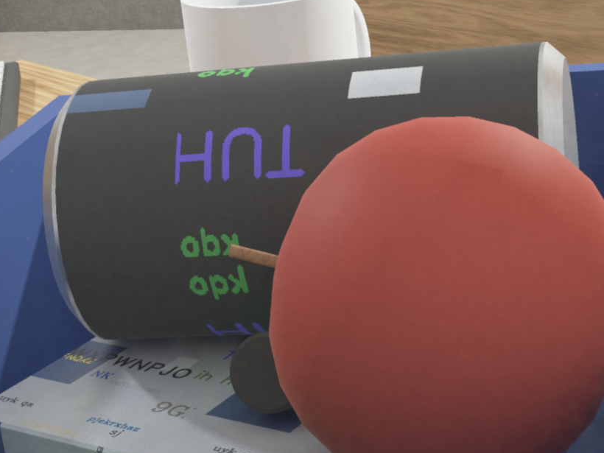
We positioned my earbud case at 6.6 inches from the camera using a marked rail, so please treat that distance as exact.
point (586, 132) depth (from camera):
17.5 inches.
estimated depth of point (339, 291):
10.3 inches.
